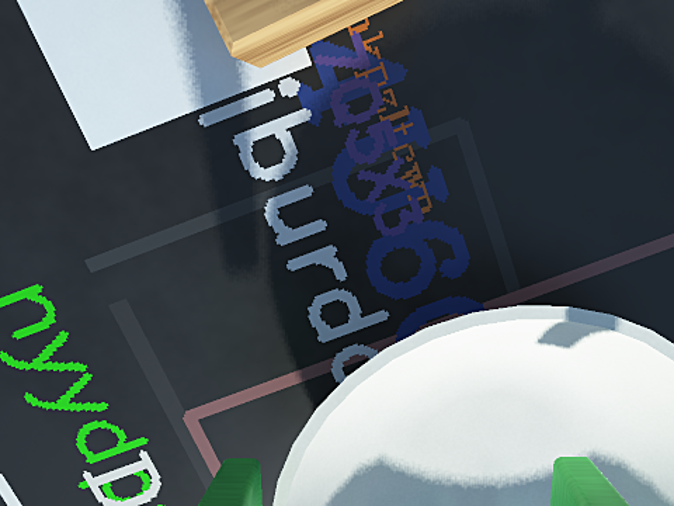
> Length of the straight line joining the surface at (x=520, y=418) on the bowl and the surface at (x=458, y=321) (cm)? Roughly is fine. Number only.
5
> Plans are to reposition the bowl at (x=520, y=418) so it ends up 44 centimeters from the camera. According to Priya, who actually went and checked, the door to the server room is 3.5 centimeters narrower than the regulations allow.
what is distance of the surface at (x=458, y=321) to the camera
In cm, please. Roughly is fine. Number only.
11
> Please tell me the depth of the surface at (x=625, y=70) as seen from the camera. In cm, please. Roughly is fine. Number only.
13
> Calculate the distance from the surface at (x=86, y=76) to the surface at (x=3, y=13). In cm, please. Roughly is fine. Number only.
2
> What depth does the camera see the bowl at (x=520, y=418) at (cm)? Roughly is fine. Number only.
15
